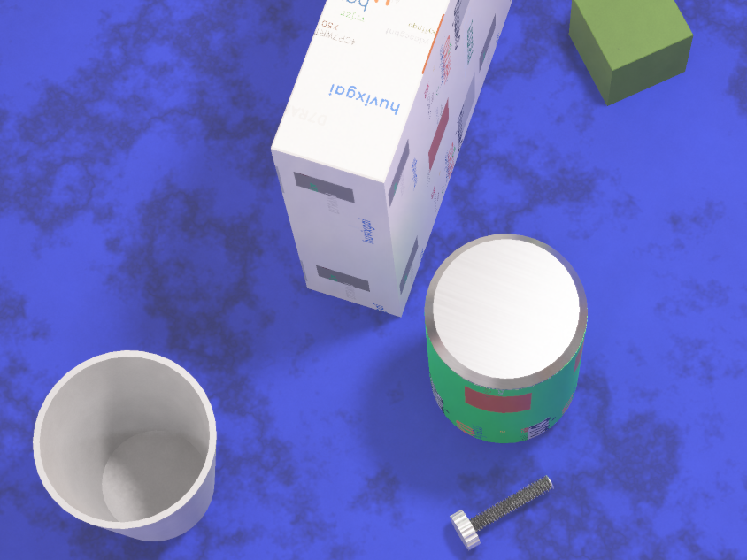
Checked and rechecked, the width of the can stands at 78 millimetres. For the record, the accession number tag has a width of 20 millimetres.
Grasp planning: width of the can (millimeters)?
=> 78
